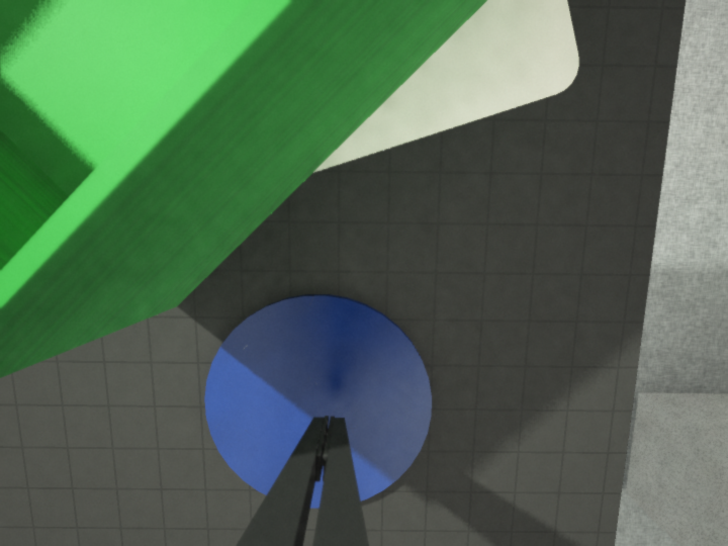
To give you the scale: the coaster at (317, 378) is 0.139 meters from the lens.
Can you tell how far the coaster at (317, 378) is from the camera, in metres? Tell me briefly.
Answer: The camera sees the coaster at (317, 378) at a depth of 0.139 meters.
